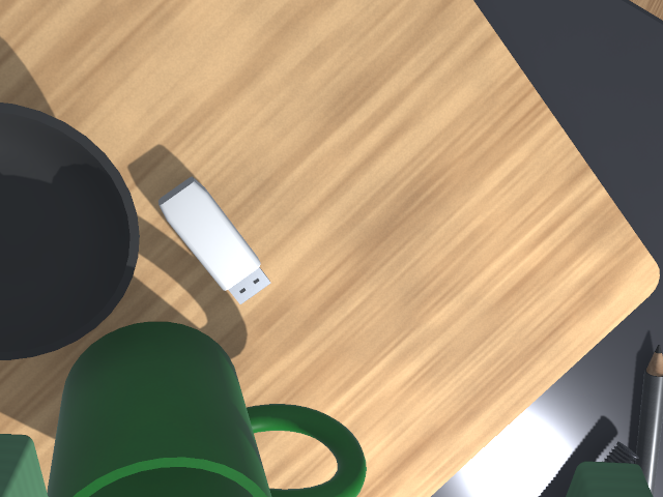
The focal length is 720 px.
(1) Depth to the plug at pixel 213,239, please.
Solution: Looks like 253 mm.
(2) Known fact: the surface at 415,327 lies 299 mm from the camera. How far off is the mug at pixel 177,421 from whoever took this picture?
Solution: Depth: 207 mm.
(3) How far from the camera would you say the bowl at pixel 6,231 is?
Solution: That's 240 mm.
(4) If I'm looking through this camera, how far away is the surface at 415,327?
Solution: From what you told me, 299 mm.
